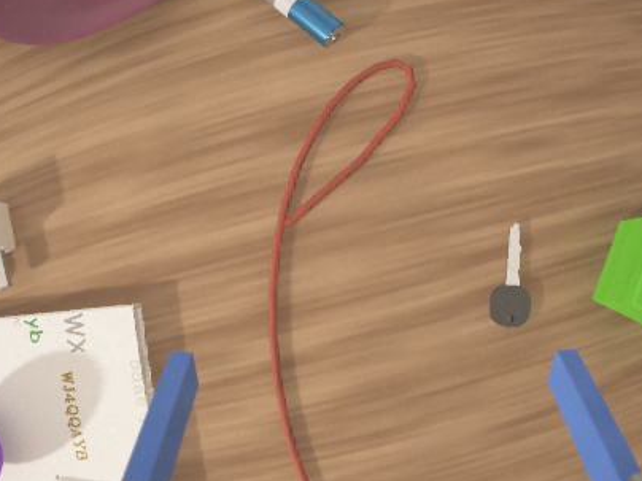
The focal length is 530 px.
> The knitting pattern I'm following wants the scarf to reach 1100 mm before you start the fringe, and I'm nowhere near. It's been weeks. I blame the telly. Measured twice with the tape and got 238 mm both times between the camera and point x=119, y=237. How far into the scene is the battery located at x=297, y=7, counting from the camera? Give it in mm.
The depth is 224 mm.
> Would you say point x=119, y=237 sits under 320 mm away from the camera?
Yes.
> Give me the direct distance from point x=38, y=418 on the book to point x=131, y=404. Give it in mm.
It comes to 55 mm.
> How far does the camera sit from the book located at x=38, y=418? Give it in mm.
225 mm.
